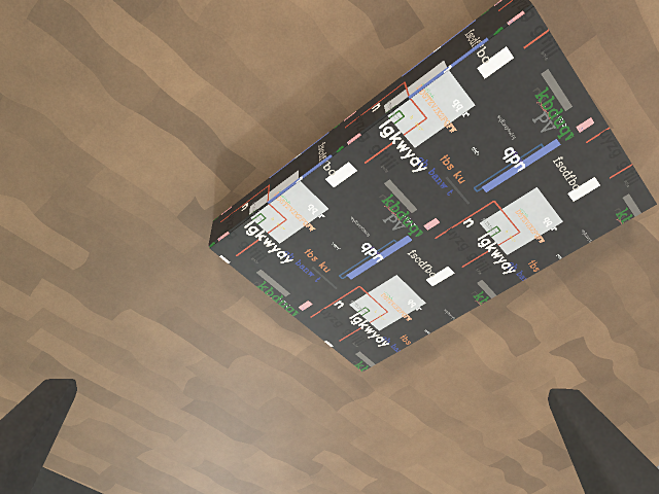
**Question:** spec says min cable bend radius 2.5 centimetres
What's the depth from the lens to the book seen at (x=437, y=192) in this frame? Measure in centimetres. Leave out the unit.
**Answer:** 30.1

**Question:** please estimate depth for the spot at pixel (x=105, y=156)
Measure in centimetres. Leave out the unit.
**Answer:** 30.9

